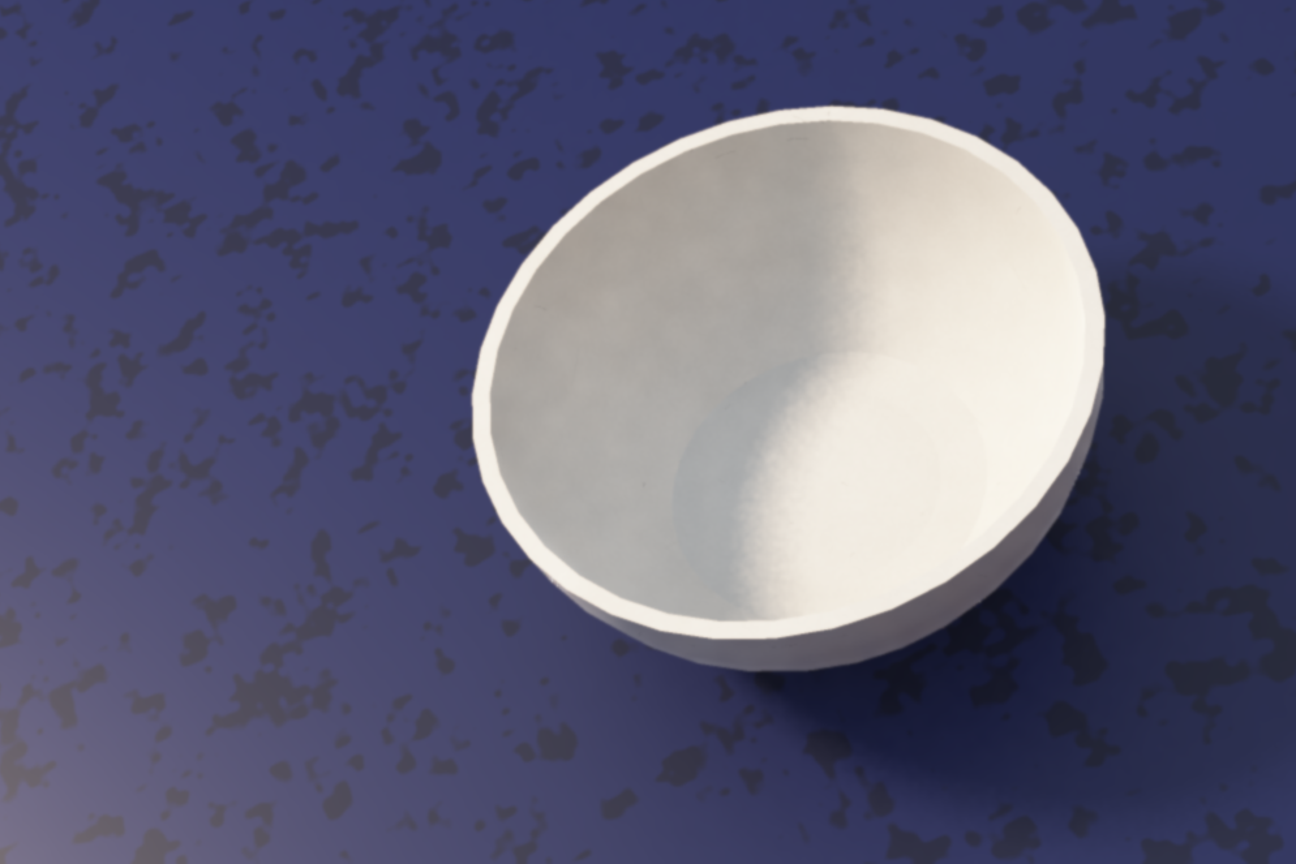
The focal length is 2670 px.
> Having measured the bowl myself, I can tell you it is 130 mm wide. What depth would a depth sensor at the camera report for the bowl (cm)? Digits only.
59.9
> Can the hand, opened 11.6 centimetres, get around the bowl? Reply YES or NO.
NO.
